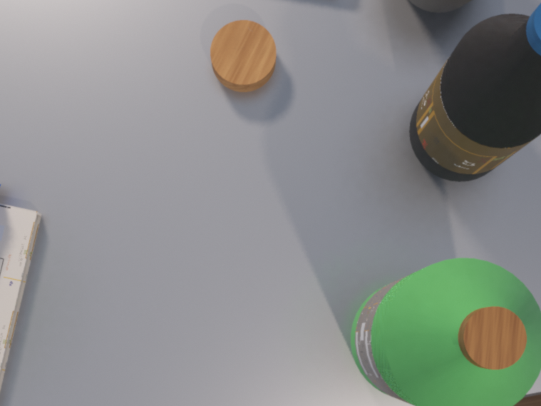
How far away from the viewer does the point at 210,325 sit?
33.7 inches, roughly.
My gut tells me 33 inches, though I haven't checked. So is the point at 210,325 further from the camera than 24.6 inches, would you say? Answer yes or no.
yes
